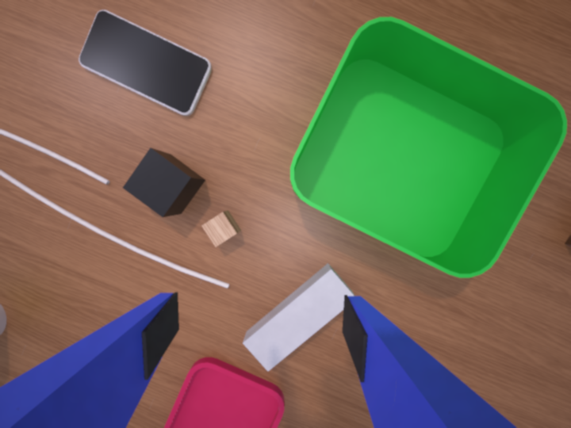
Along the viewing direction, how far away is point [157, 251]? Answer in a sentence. The depth is 35 cm.
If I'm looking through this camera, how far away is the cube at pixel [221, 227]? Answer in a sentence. I'd estimate 31.8 cm.
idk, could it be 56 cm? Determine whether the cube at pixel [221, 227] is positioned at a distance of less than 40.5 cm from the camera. yes
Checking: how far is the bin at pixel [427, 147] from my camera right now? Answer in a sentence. It's 33.1 cm away.
